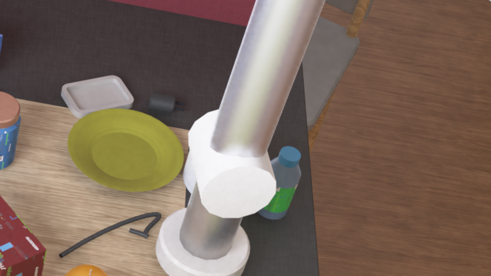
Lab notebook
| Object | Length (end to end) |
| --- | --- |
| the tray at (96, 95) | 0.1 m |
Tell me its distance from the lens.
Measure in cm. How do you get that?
Real size ≈ 10.0 cm (from the question)
Opposite edges: (65, 102), (128, 90)
Apparent size = √((128 − 65)² + (102 − 90)²) = 64 px
Focal length ≈ 1180 px
Depth = focal length × real size / apparent size = 1180 × 10.0 / 64 = 184.4 cm
